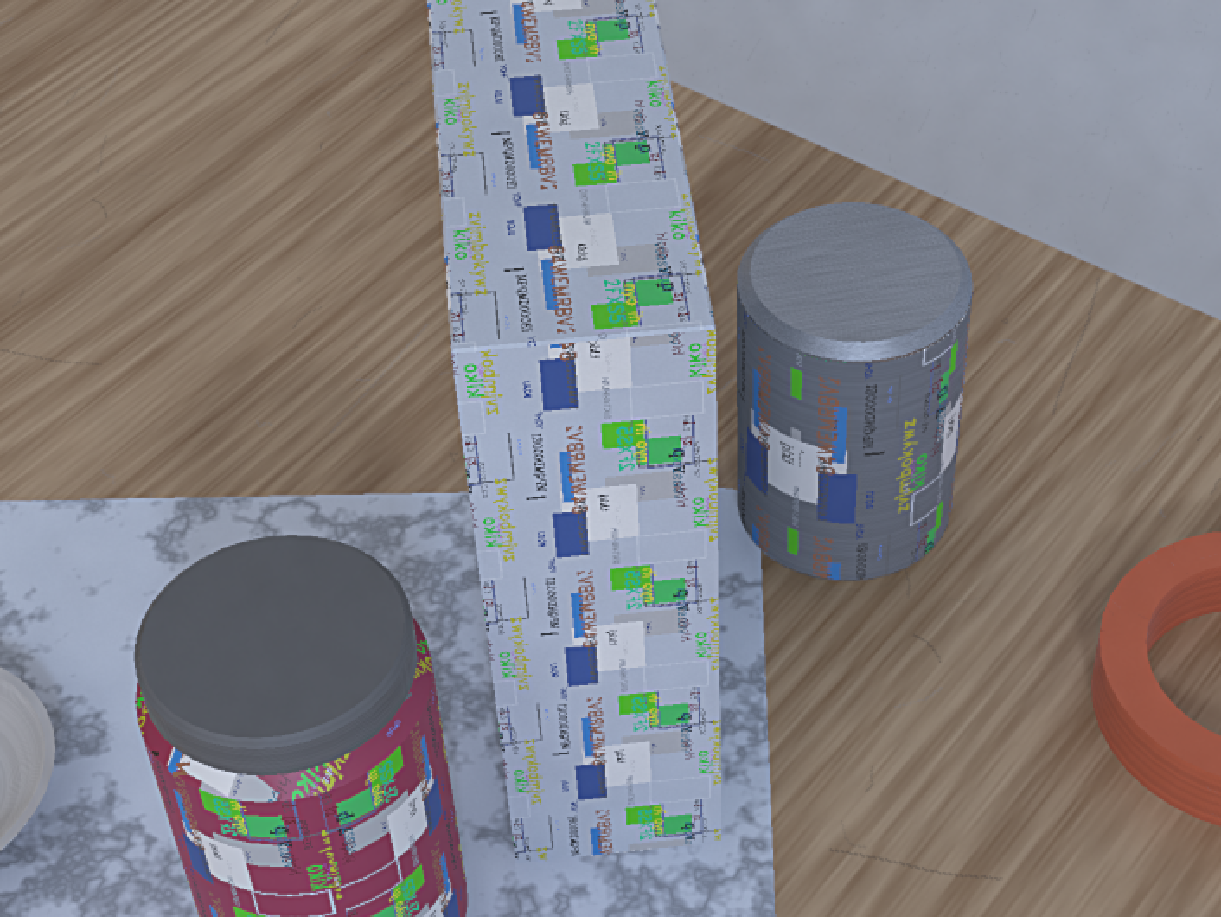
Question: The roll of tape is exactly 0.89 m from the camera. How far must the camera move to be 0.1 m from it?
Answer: 0.79 m

